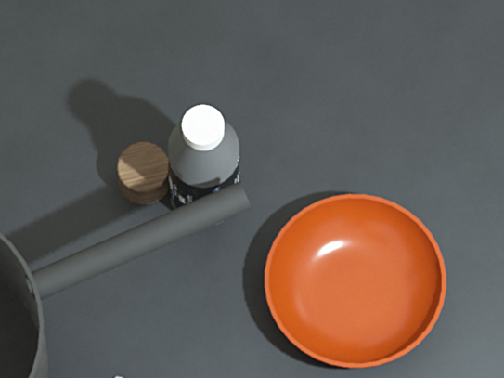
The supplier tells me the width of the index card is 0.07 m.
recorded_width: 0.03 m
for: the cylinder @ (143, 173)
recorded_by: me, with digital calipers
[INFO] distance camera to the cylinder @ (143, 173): 1.85 m.
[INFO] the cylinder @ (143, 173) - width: 0.03 m.
